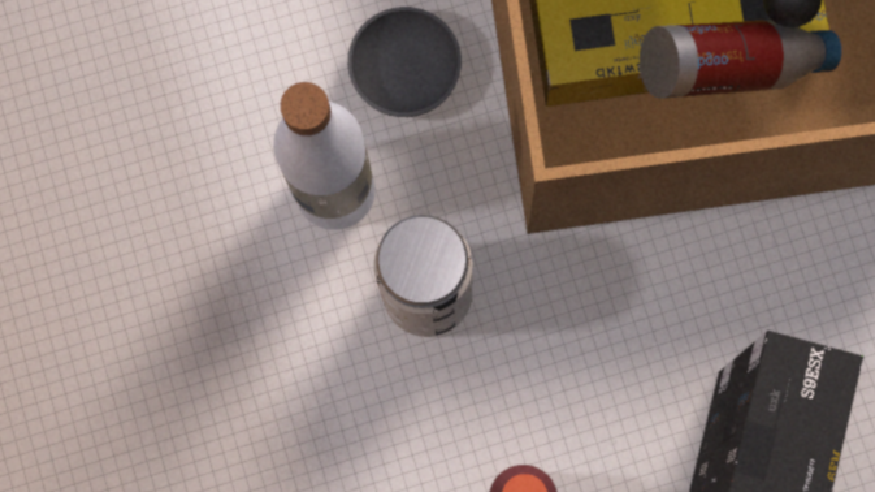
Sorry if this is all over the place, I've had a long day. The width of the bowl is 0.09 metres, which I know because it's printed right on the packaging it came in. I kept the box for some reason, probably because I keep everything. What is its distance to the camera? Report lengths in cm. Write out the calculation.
Physical size ≈ 9.0 cm (given)
Edges: (347, 61), (460, 61)
Size in the image = 460 - 347 = 113 px
Focal length ≈ 1680 px
Distance from the camera = focal length * physical size / size in the image = 1680 * 9.0 / 113 = 133.8 cm
